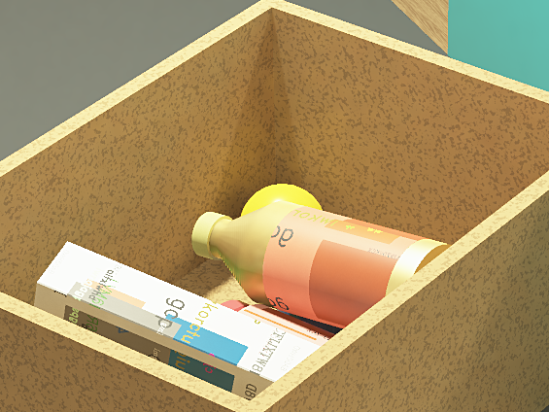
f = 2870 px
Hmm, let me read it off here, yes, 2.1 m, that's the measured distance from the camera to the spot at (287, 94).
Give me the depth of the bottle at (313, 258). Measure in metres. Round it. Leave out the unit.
1.9

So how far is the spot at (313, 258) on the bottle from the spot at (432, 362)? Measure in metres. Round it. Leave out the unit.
0.1

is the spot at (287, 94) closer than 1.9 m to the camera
No

